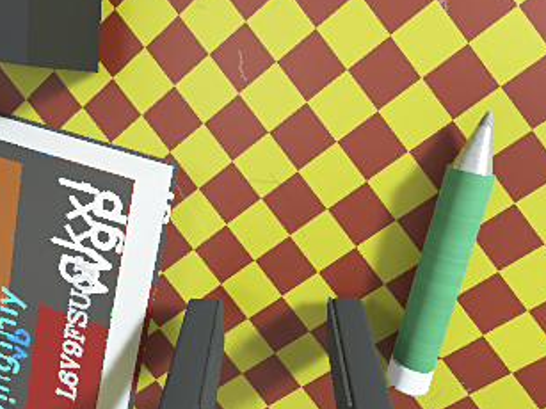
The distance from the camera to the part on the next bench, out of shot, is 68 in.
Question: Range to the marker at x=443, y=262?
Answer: 4.9 in or so.

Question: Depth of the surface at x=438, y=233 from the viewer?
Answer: Around 4.9 in.

